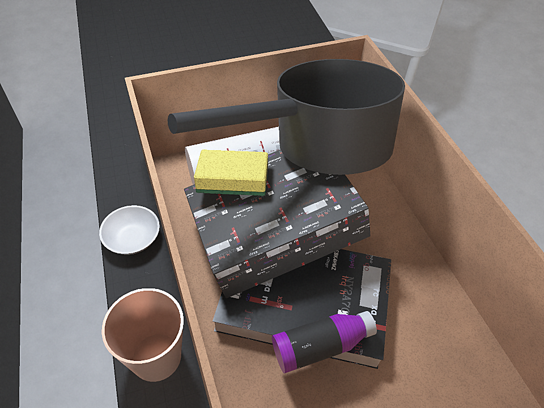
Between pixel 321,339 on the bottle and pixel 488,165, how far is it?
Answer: 1.486 m
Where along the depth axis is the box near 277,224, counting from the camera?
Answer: 0.631 m
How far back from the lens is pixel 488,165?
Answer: 1.814 m
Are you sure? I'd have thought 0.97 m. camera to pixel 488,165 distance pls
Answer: 1.814 m
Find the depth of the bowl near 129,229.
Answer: 0.747 m
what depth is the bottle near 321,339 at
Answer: 0.571 m
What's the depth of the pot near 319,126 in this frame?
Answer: 0.603 m
